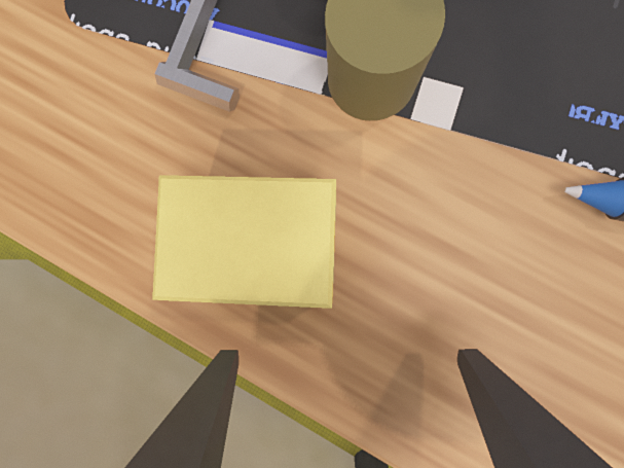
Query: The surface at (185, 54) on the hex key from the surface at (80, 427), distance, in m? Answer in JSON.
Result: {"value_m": 0.654}
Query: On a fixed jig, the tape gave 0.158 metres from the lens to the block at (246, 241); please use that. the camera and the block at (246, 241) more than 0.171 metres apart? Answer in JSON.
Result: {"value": false}
